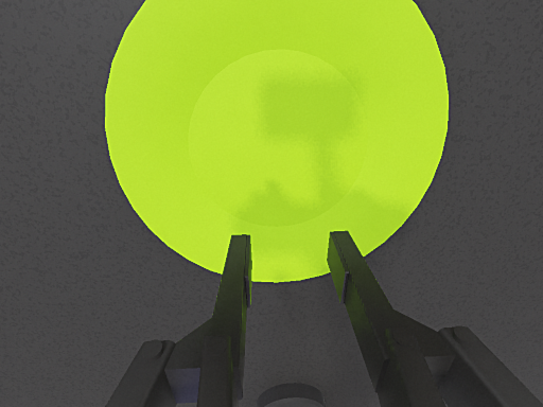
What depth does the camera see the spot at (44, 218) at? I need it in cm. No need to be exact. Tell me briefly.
Close to 22 centimetres.
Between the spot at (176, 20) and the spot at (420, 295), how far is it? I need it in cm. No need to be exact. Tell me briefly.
Around 31 centimetres.
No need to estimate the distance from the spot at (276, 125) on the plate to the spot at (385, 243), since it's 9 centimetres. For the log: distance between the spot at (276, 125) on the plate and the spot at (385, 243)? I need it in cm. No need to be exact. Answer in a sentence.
You said it's 9 centimetres.
